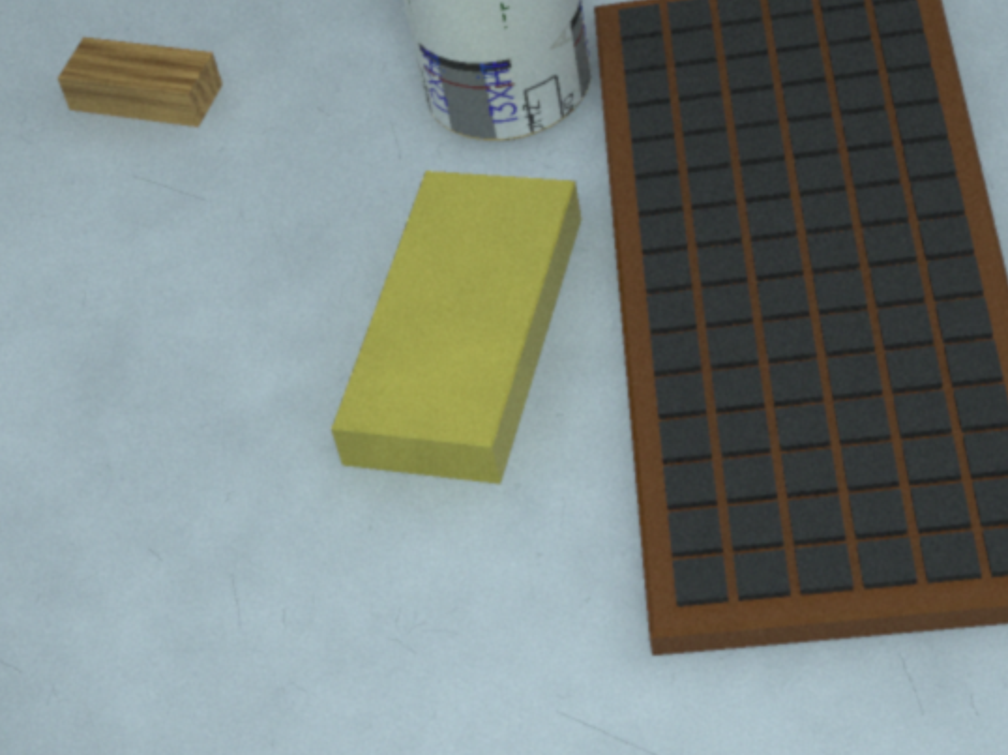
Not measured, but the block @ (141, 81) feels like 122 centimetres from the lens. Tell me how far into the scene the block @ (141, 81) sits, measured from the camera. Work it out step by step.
Real size ≈ 6.5 cm
Edge pixels: (63, 70), (217, 91)
Apparent size = sqrt((217 - 63)^2 + (91 - 70)^2) = 155 px
Focal length ≈ 2250 px
Depth = focal length * real size / apparent size = 2250 * 6.5 / 155 = 94.4 cm
